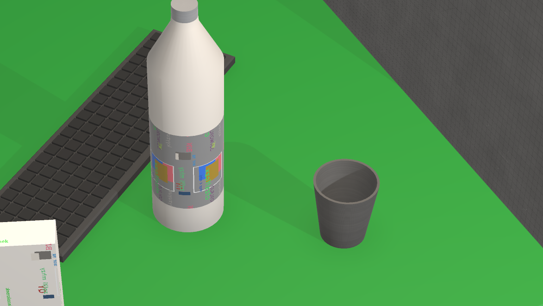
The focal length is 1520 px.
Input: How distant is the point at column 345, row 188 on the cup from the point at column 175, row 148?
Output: 0.22 m
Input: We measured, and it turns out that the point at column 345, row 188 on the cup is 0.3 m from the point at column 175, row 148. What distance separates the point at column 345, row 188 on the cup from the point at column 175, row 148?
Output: 0.3 m
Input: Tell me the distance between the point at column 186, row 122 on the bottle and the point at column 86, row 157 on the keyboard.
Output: 0.32 m
